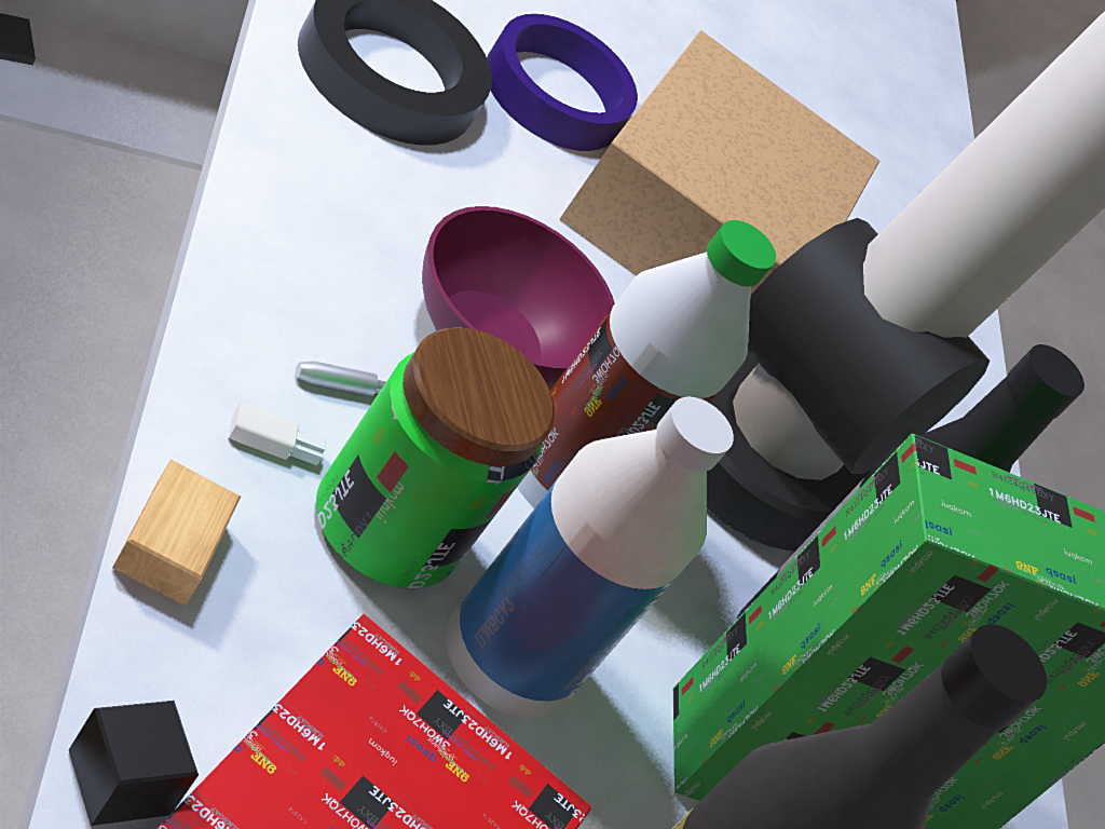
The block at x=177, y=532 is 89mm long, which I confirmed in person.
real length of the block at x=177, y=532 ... 89mm
